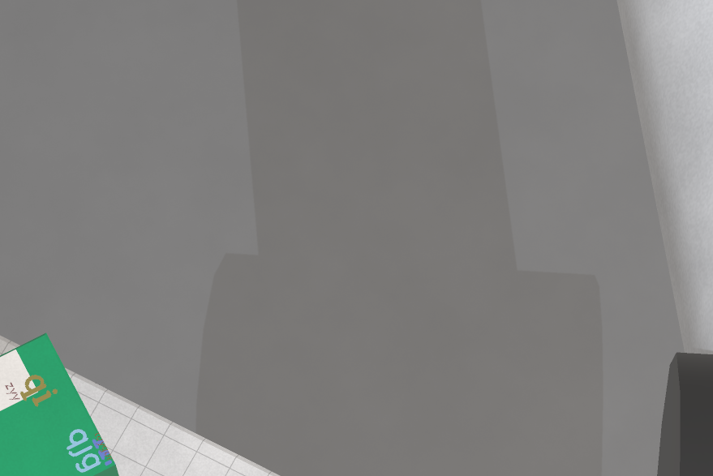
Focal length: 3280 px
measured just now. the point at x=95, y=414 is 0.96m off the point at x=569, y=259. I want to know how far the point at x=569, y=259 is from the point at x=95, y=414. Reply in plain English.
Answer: From the point at x=569, y=259 to the point at x=95, y=414 it is 0.96m.
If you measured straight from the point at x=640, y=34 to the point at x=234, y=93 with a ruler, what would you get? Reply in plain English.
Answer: Measured point to point, the point at x=640, y=34 and the point at x=234, y=93 are 1.767m apart.
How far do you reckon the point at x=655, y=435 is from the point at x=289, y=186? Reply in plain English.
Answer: In the real scene, the point at x=655, y=435 and the point at x=289, y=186 are separated by 0.358m, point to point.
